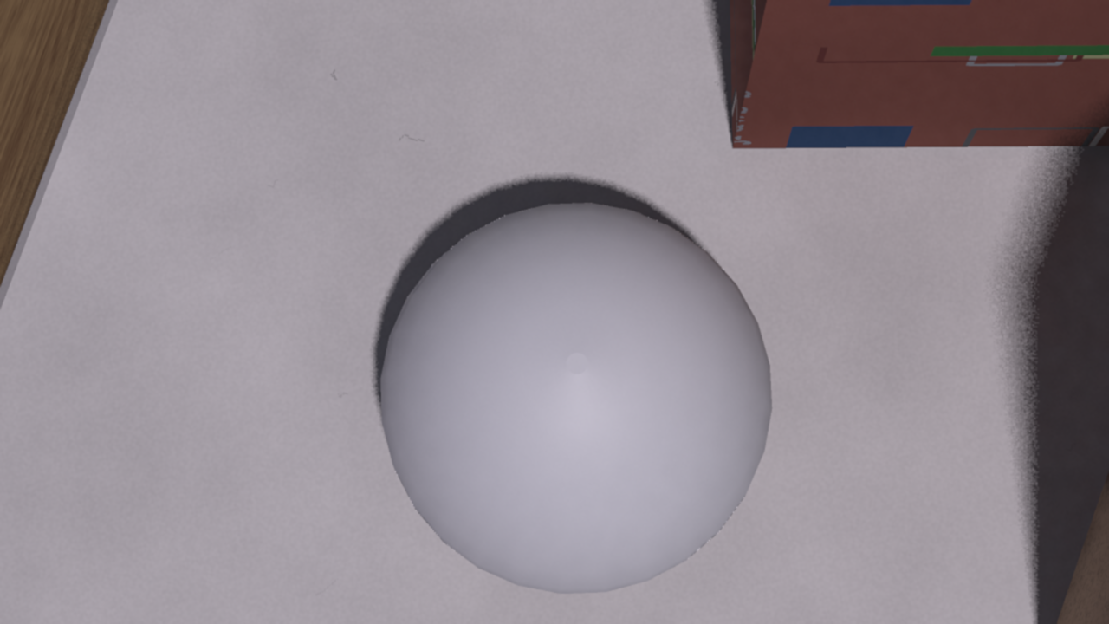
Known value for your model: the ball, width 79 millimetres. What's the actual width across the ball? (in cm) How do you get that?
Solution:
Physical size = 7.9 cm (as stated)
There's nothing to calculate: the width is 7.9 cm.
